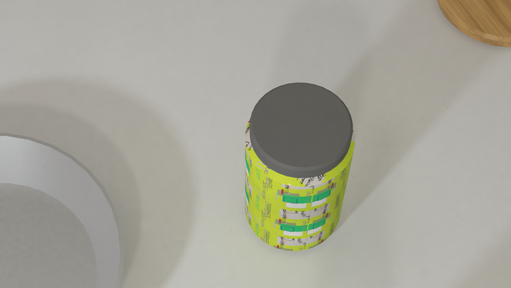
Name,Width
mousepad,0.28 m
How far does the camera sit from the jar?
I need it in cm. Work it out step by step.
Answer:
Physical span ~ 8.0 cm
Endpoints: (245, 166), (350, 166)
Apparent span = 350 - 245 = 105 px
Focal length ~ 900 px
Depth = focal length * physical span / apparent span = 900 * 8.0 / 105 = 68.6 cm
